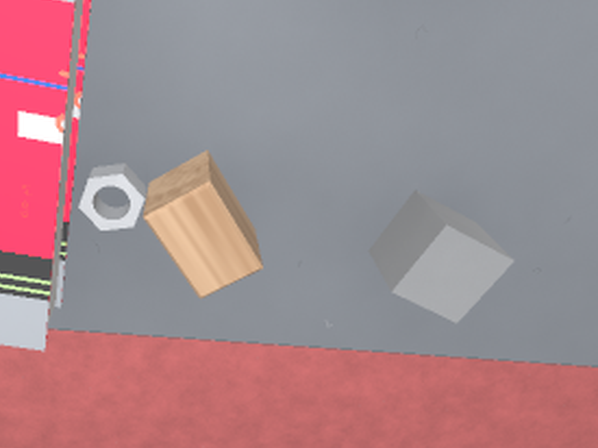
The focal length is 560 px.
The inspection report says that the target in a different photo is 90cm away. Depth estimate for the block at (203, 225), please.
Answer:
Roughly 16.4cm.
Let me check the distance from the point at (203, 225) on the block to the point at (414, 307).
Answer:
The distance is about 10.2cm.
